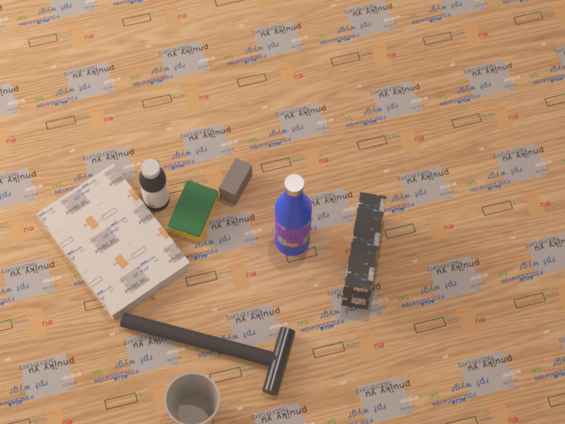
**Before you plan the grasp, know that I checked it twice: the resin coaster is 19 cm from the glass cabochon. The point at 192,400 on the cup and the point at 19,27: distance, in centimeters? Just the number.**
78

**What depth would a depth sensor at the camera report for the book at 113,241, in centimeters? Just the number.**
221

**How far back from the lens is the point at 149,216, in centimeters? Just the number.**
223

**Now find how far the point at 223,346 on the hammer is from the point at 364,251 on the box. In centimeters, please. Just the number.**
28

